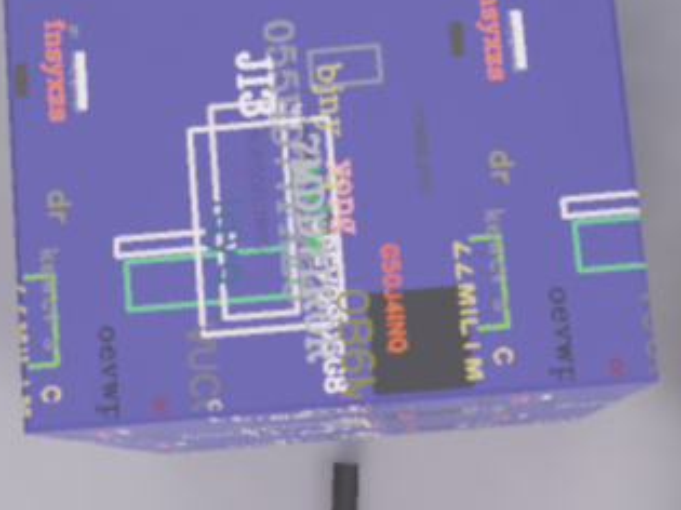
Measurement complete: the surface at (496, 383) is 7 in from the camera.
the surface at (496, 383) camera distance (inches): 7
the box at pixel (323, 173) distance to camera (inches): 7
